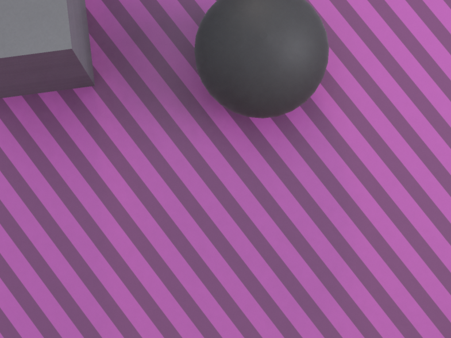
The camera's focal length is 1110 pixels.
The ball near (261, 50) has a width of 4.2 centimeters.
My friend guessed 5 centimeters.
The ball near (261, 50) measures 4.2 centimeters across.
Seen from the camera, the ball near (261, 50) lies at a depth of 33.1 centimeters.
